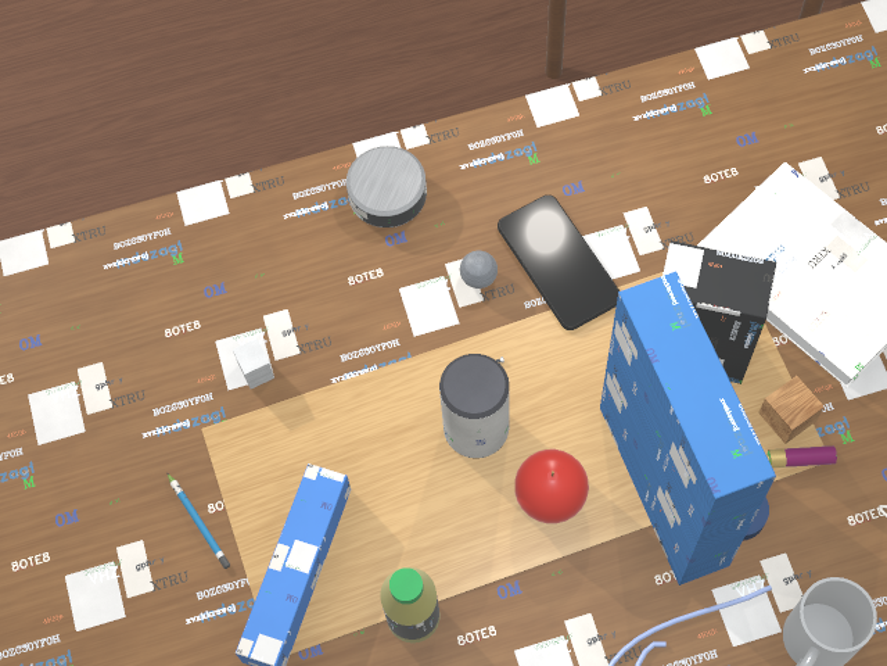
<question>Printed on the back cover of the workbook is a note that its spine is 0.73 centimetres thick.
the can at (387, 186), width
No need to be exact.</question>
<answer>8 centimetres</answer>
